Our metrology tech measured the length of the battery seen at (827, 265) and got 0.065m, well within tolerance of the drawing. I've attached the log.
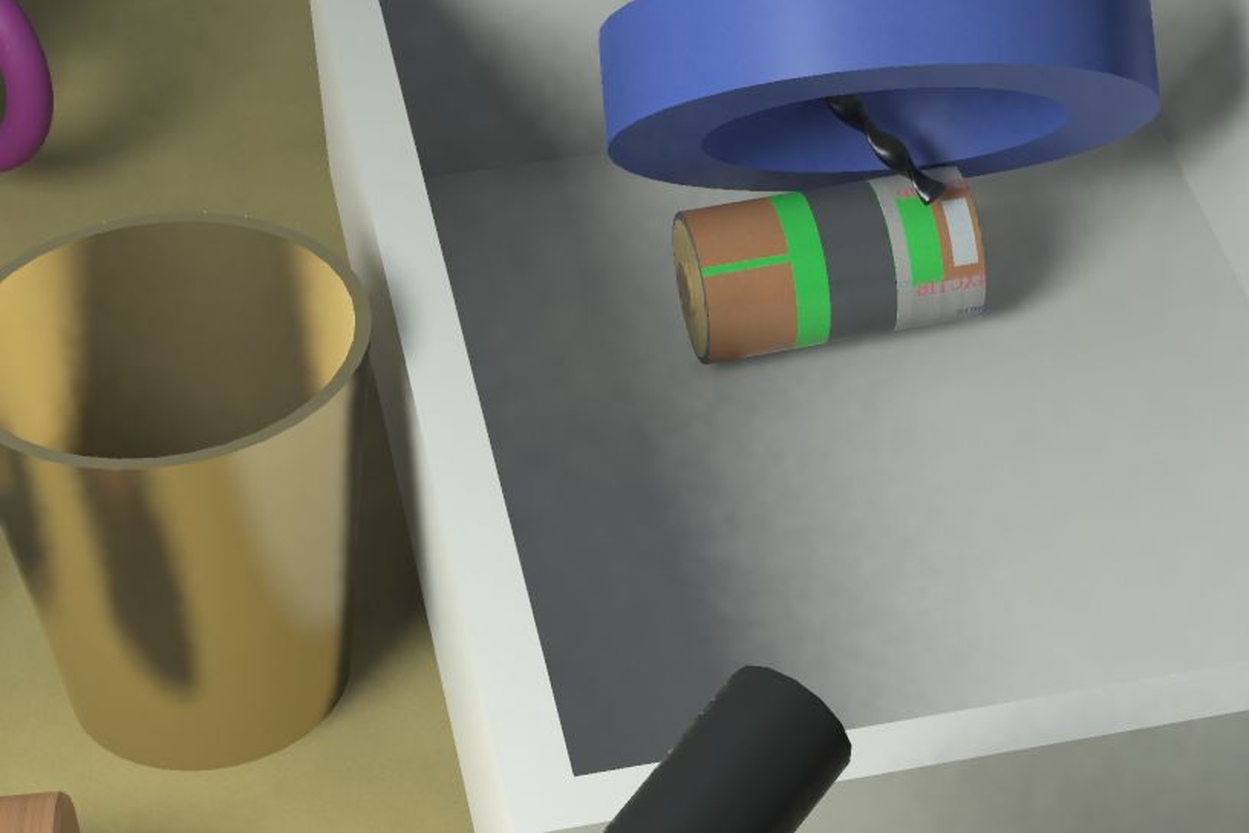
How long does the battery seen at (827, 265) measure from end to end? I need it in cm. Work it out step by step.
Actual size = 6.5 cm (as stated)
No estimate is needed, so the answer is 6.5 cm.
